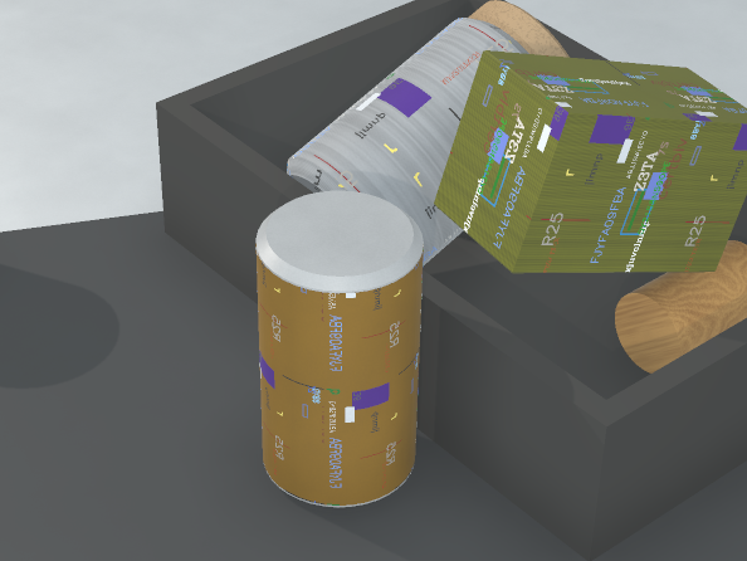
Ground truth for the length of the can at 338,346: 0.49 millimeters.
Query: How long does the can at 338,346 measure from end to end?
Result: I think there's been a mix-up: it looks like 132 millimeters, not 0.49 millimeters.
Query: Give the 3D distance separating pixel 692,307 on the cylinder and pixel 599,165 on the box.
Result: ~99 millimeters
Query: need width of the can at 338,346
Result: ~64 millimeters
